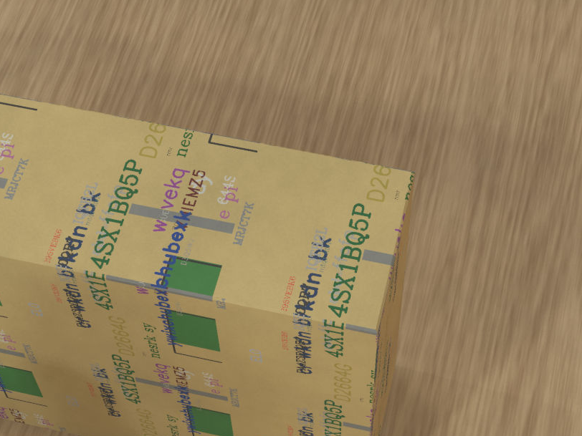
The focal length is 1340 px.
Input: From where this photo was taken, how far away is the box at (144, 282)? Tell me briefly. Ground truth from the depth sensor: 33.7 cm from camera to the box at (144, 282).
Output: The box at (144, 282) has a depth from the camera of 33.7 cm.
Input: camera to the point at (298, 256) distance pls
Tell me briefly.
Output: The point at (298, 256) has a depth from the camera of 34 cm.
